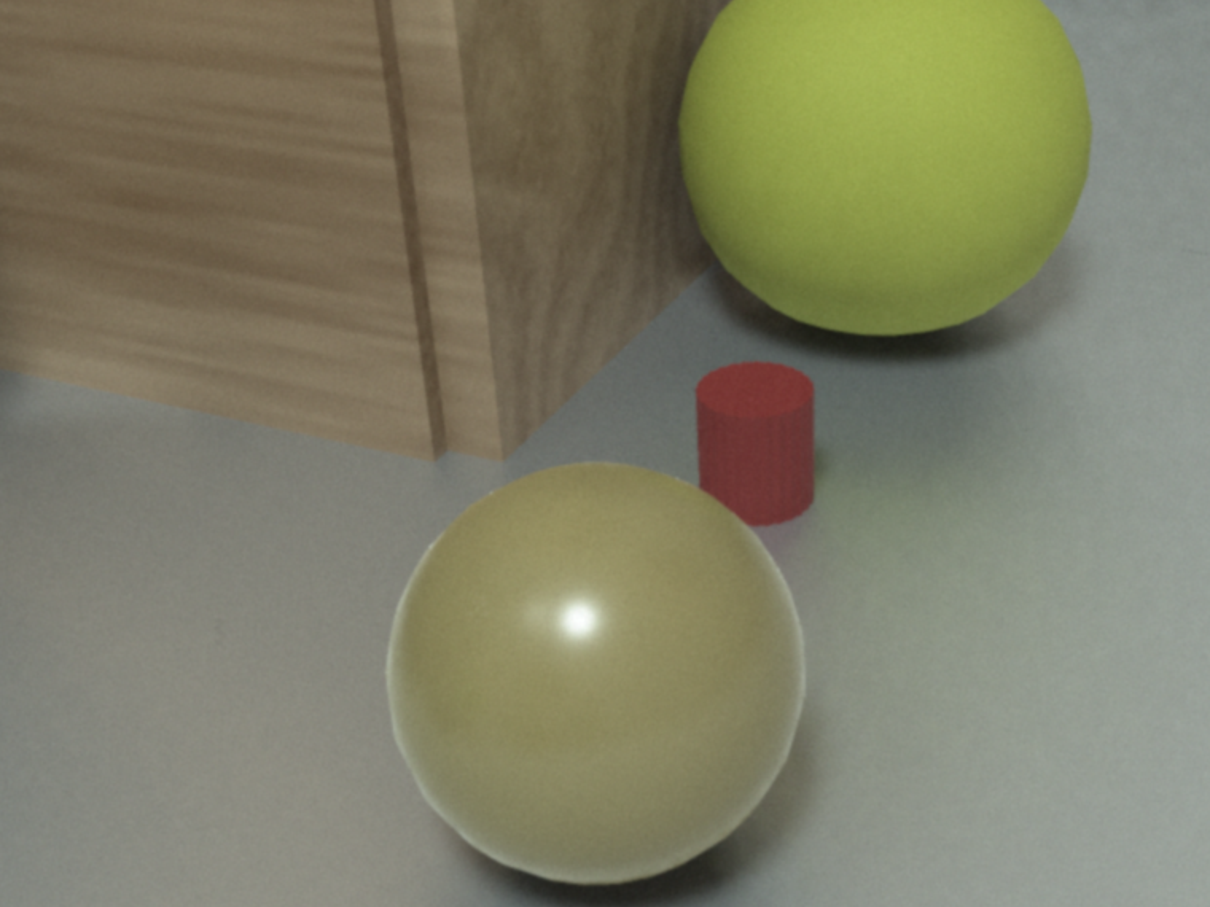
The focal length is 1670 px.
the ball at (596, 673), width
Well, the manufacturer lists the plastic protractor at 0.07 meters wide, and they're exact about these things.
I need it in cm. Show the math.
Depth: about 15.1 cm
Opposite edges: (447, 821), (744, 524)
Size in the image = sqrt((744 - 447)^2 + (821 - 524)^2) = 420 px
Physical size = depth * size in the image / focal length = 15.1 * 420 / 1670 = 3.8 cm
